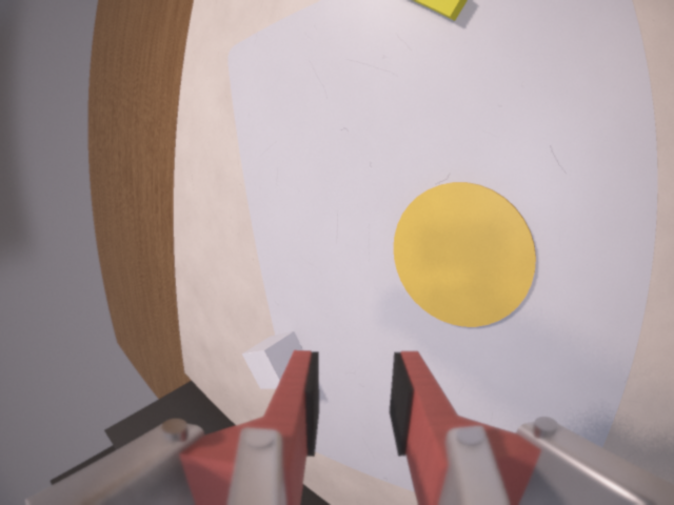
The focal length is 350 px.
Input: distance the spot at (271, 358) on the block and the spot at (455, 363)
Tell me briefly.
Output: Close to 0.172 meters.
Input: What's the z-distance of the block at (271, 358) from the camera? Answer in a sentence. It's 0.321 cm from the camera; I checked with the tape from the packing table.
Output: I think there's been a mix-up: it looks like 0.321 meters, not 0.321 cm.
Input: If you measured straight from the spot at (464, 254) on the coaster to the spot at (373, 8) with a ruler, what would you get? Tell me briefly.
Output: Just about 0.183 meters.
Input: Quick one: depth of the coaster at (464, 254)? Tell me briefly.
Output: Close to 0.217 meters.
